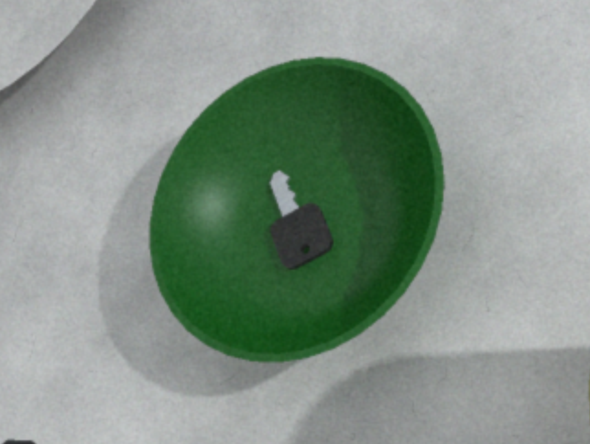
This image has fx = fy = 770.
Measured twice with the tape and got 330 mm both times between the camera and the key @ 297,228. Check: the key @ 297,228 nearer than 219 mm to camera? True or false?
false
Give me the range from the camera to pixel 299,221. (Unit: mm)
about 331 mm
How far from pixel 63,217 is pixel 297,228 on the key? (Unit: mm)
about 138 mm
